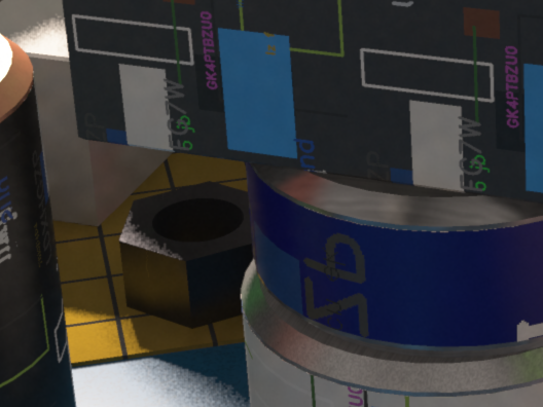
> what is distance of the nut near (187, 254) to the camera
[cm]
57 cm
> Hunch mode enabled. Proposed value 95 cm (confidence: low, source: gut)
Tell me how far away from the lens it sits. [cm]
57 cm
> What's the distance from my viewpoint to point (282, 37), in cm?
41.1 cm
